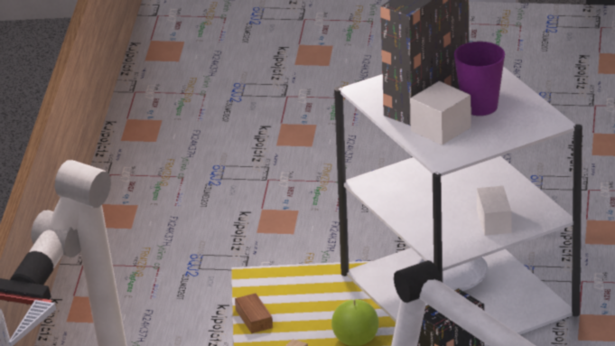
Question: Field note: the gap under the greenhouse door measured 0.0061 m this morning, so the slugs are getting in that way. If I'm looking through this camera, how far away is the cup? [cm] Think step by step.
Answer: Physical size ≈ 12.4 cm
Edge pixels: (479, 42), (479, 115)
Apparent size = 115 − 42 = 73 px
Focal length ≈ 3270 px
Depth = focal length × physical size ÷ apparent size = 3270 × 12.4 ÷ 73 = 555.5 cm
